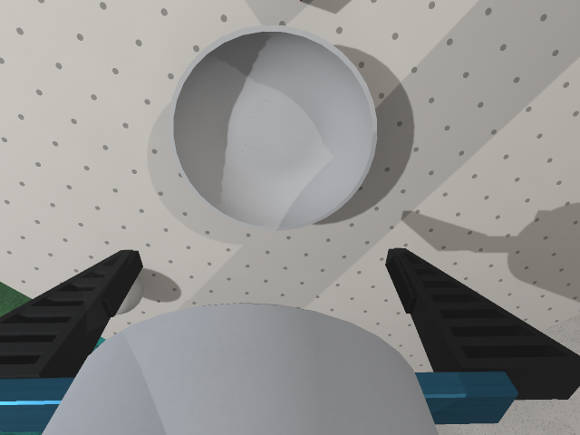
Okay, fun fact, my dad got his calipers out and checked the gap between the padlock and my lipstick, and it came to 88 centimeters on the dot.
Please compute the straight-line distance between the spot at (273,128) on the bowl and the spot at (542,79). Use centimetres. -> 18.9
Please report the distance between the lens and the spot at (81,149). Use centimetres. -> 23.6
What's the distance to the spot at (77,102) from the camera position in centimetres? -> 21.9
